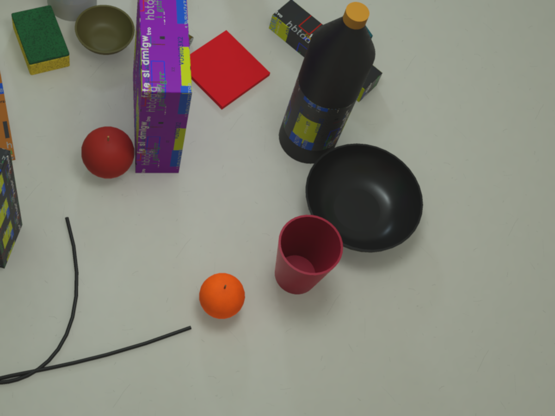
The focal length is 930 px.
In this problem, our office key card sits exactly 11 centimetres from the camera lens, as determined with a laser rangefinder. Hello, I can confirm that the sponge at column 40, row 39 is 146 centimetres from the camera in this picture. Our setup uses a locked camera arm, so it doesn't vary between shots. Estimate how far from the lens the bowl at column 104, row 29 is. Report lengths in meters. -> 1.53
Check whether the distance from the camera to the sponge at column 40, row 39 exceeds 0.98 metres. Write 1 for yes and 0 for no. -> 1
